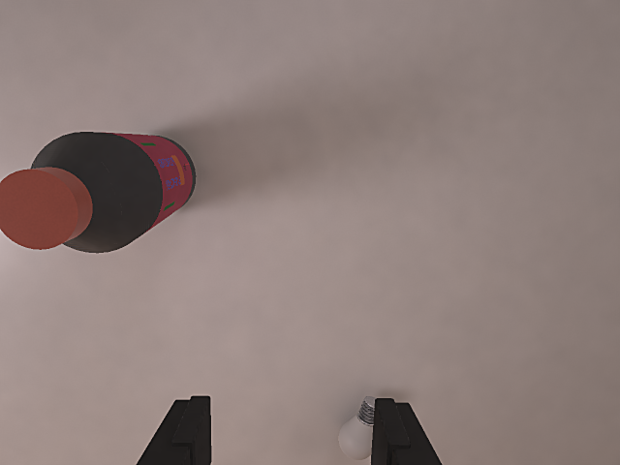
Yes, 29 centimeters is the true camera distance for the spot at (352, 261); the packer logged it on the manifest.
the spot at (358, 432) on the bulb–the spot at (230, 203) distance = 17.9 centimeters
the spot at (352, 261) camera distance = 29 centimeters
